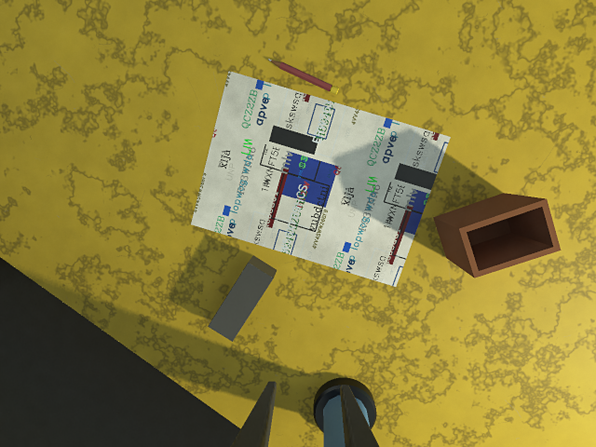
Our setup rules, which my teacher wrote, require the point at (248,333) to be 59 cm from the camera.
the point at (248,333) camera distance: 50 cm
